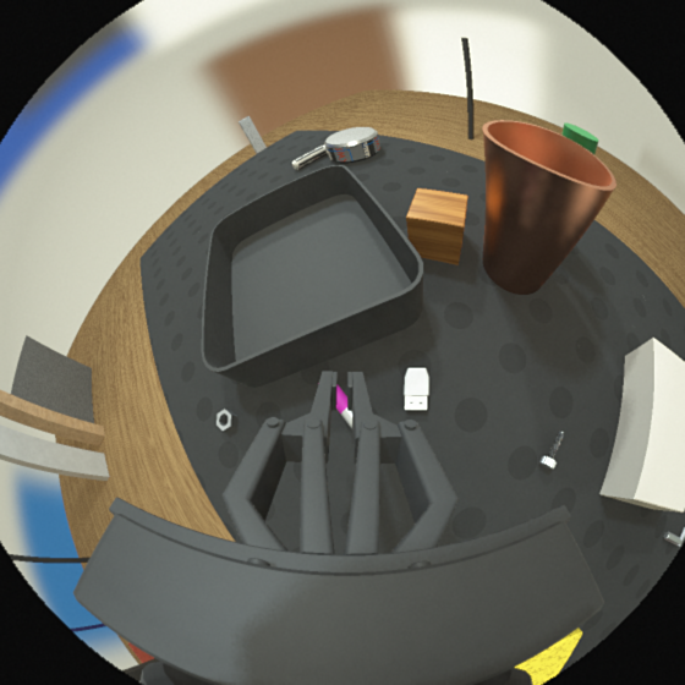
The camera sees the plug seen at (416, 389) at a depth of 15.1 cm.
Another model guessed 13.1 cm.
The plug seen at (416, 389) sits 15.1 cm from the camera.
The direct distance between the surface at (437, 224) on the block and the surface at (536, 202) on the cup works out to 8.1 cm.
